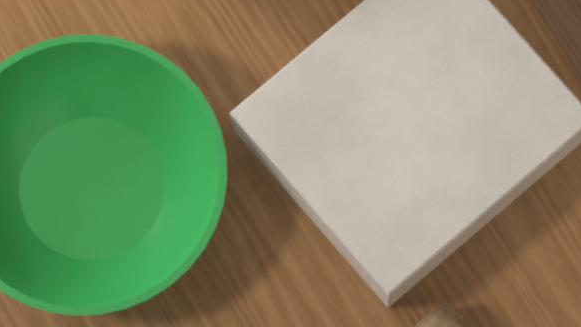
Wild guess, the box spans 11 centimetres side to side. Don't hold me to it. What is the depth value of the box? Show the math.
Physical span: about 10.4 cm
Edge pixels: (305, 212), (517, 31)
Apparent span = sqrt((517 - 305)^2 + (212 - 31)^2) = 279 px
Focal length: about 3010 px
Distance = focal length * physical span / apparent span = 3010 * 10.4 / 279 = 112.2 cm
